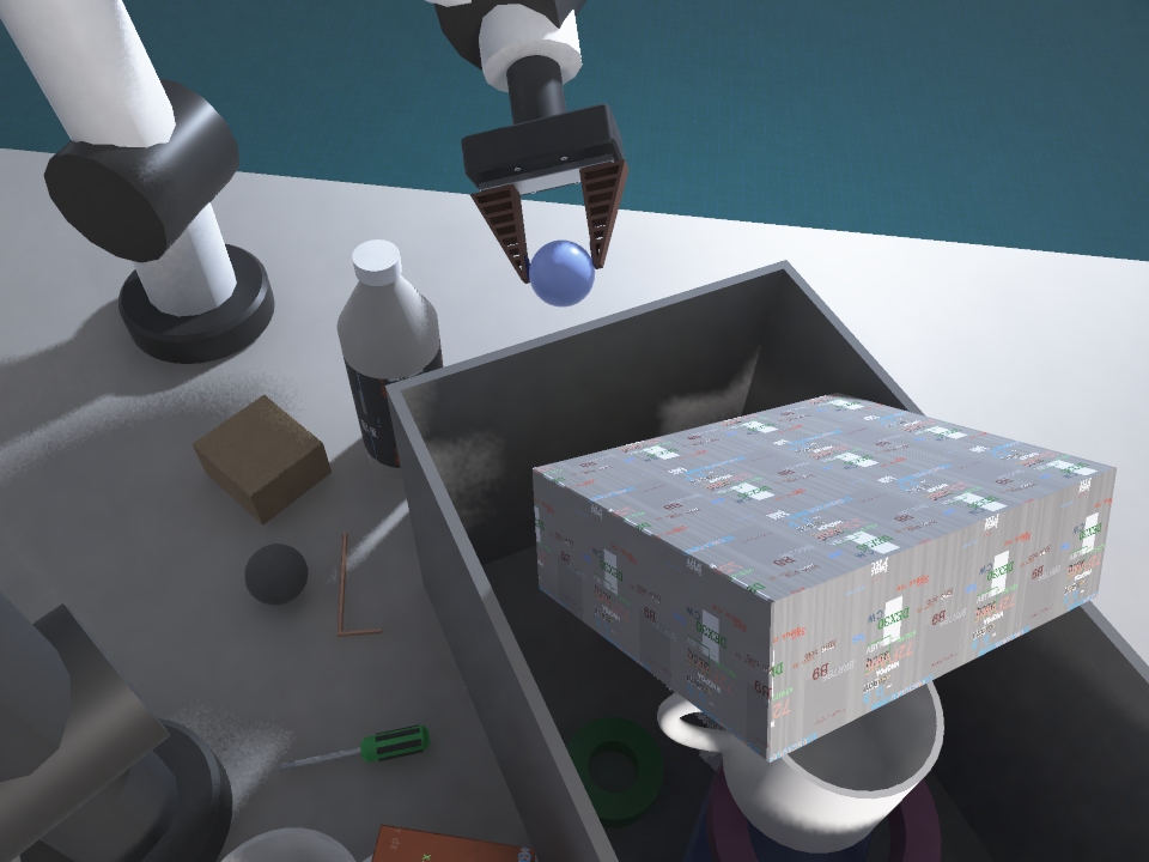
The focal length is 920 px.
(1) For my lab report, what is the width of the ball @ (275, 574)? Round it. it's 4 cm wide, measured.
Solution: 4 cm
